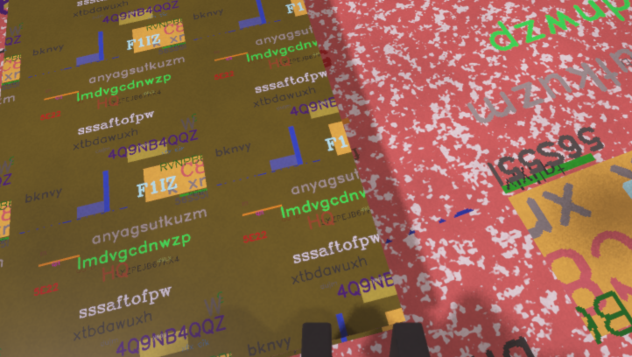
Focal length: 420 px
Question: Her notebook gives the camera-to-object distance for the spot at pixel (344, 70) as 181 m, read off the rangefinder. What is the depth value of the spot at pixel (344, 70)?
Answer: It looks closer to 181 mm, so I'd double-check that 181 m.

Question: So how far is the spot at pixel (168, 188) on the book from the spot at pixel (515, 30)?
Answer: approximately 158 mm

